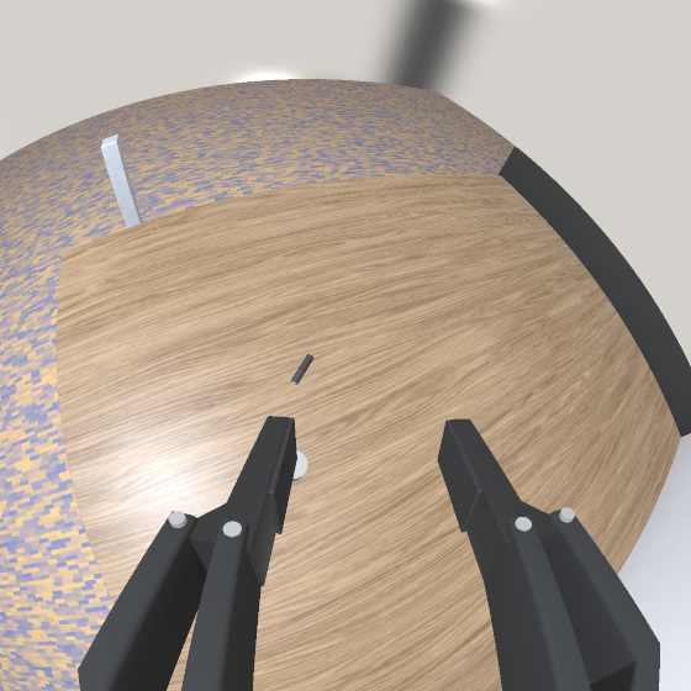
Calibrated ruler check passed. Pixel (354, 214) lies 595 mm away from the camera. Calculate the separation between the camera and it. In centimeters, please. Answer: 59.5
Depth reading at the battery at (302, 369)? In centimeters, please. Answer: 40.9
